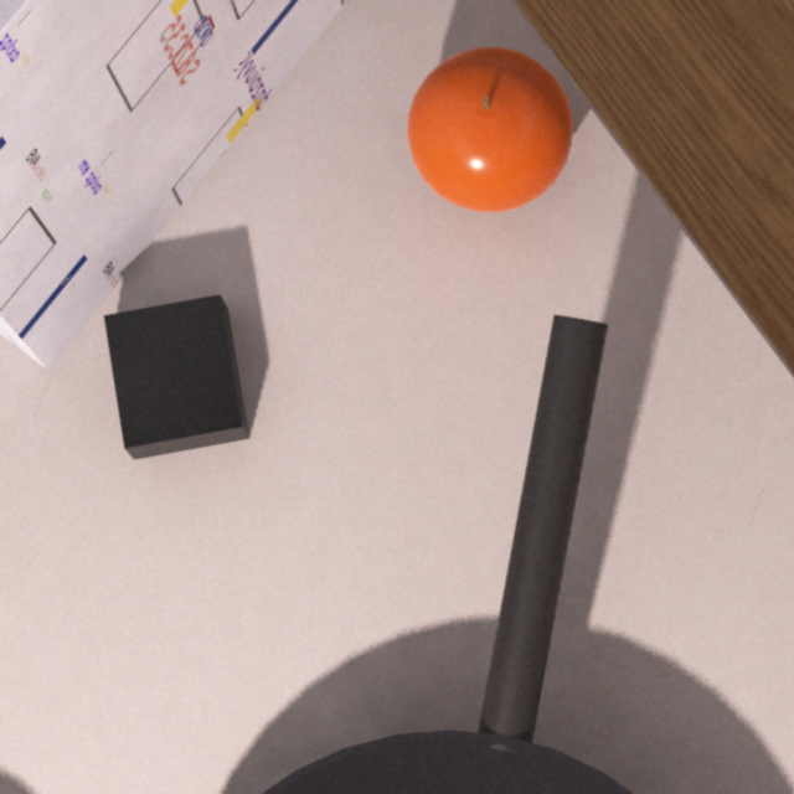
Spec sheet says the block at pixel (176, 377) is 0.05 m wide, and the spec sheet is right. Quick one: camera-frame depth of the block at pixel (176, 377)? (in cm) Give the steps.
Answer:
Physical span ≈ 5.0 cm (as stated)
Edges: (115, 387), (237, 366)
Apparent span = √((237 − 115)² + (387 − 366)²) = 124 px
Focal length ≈ 2950 px
Distance from the camera = focal length × physical span / apparent span = 2950 × 5.0 / 124 = 119.0 cm
